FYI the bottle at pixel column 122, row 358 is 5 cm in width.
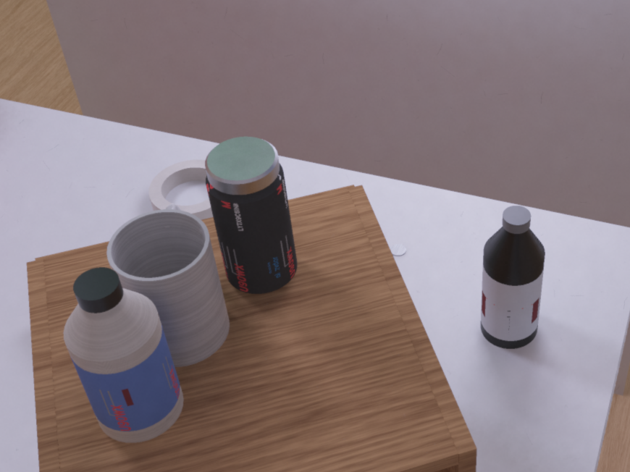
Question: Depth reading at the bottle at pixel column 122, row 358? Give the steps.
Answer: Actual size = 5.0 cm (from the question)
Opposite edges: (76, 369), (165, 339)
Apparent size = sqrt((165 - 76)^2 + (369 - 339)^2) = 94 px
Focal length ≈ 990 px
Distance = focal length * actual size / apparent size = 990 * 5.0 / 94 = 52.7 cm
